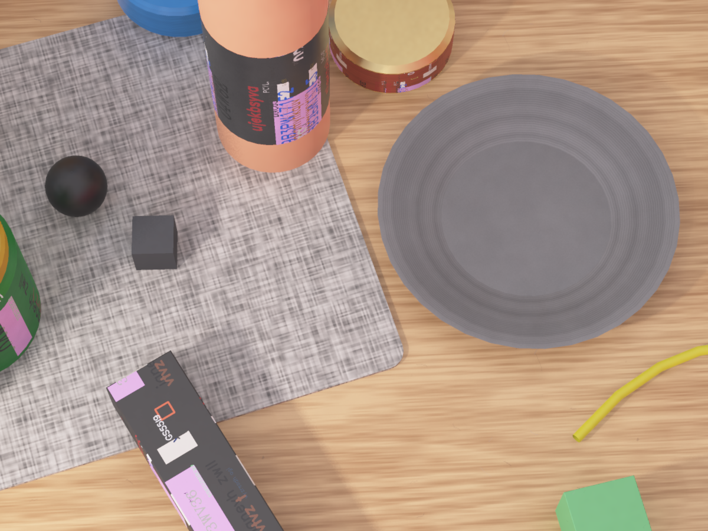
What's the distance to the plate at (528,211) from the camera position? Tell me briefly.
Estimated at 107.9 centimetres.
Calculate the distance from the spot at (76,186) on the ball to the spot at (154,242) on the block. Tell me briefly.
Straight line: 6.2 centimetres.
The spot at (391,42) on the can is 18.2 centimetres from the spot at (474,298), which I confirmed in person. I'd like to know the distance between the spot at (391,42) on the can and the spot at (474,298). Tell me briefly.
It comes to 18.2 centimetres.
